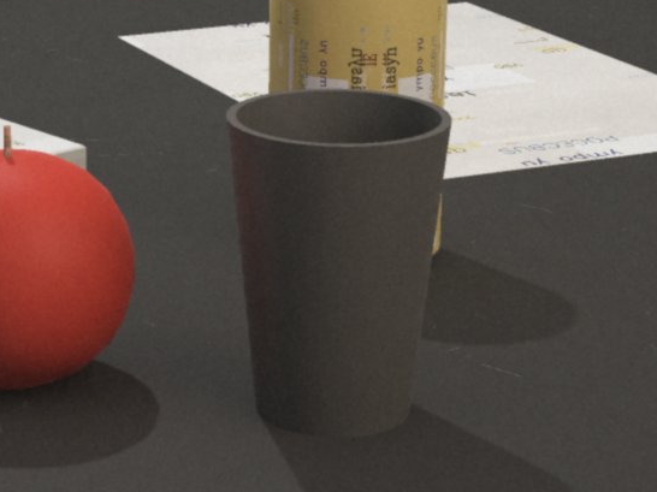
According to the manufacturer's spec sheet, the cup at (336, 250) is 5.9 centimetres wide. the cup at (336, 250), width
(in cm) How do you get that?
True size = 5.9 cm (from the question)
There's nothing to calculate: the width is 5.9 cm.
